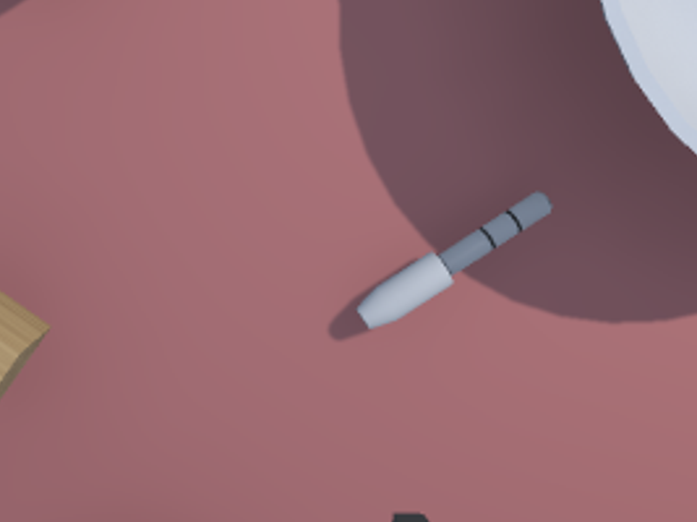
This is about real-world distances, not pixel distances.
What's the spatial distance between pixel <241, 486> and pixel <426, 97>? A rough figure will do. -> 4 inches
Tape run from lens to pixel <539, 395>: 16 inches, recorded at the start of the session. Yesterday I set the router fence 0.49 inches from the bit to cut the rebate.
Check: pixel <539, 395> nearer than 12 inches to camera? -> no
